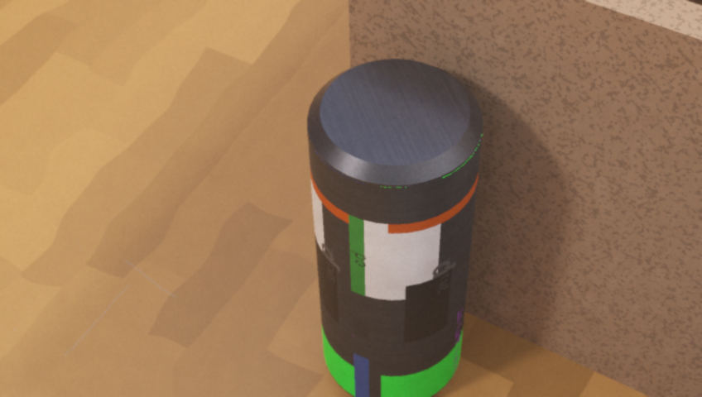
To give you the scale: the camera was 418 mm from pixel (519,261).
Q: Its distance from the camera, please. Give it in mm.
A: 418 mm
